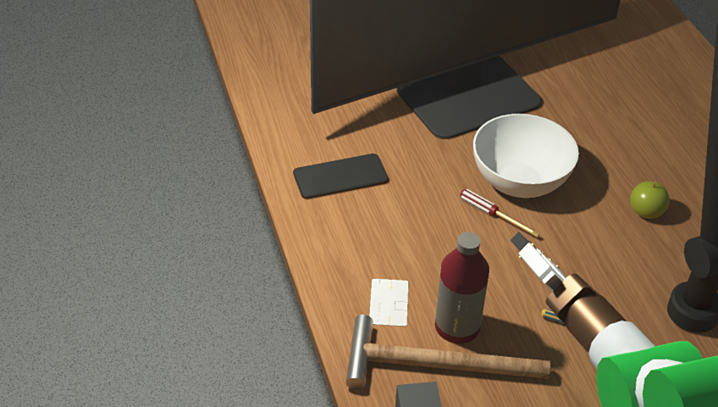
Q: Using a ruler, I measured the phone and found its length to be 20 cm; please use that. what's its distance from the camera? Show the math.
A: Real span = 20.0 cm (as stated)
Edges: (297, 184), (383, 167)
Span in the image = sqrt((383 - 297)^2 + (184 - 167)^2) = 88 px
Focal length ≈ 1070 px
Distance = focal length * real span / span in the image = 1070 * 20.0 / 88 = 243.2 cm
